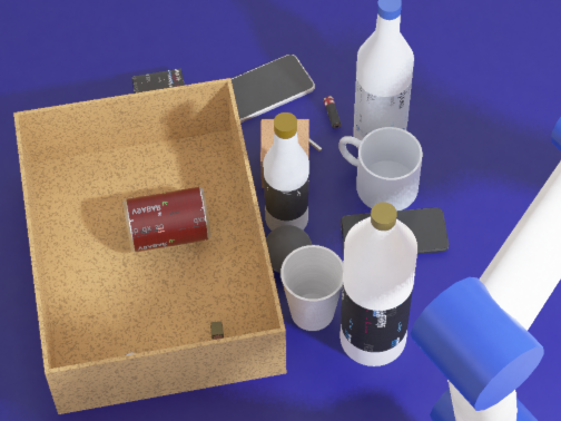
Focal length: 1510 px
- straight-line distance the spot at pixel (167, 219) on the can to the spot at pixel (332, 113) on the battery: 0.32 meters
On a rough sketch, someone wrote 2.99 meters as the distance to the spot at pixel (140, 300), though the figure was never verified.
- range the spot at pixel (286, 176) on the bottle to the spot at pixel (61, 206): 0.35 meters
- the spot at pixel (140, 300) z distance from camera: 2.04 meters
